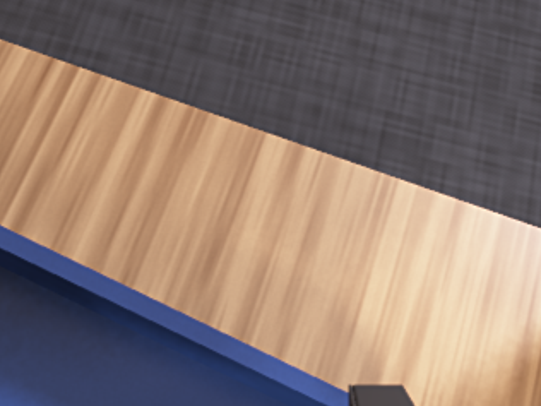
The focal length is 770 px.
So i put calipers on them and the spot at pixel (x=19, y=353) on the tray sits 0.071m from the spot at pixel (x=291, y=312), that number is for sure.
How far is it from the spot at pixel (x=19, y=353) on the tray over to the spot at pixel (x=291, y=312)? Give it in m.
0.071m
